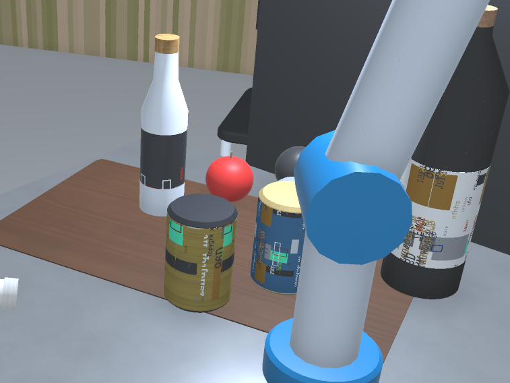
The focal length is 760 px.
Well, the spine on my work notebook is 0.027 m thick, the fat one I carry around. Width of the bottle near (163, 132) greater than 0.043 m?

Yes.

